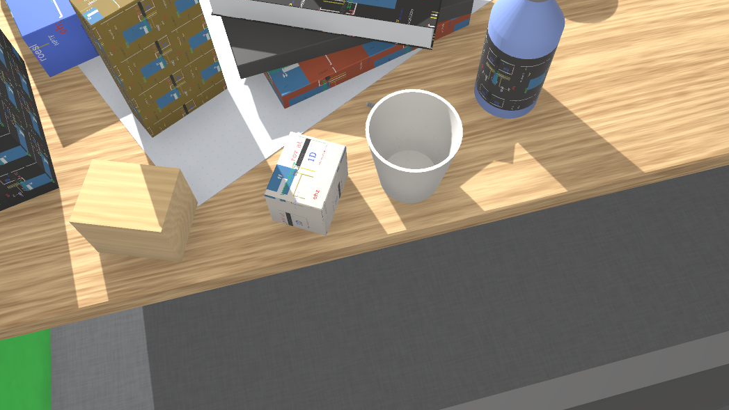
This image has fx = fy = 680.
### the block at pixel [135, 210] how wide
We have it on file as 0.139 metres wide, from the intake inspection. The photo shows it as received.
0.139 metres

